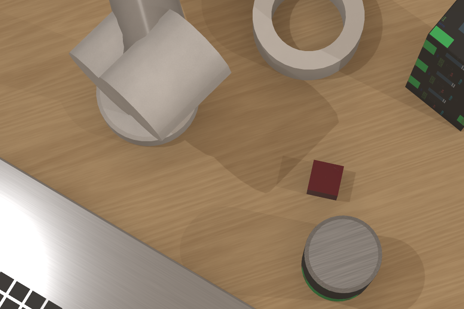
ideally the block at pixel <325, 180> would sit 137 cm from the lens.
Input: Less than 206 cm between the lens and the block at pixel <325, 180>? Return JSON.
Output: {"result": true}
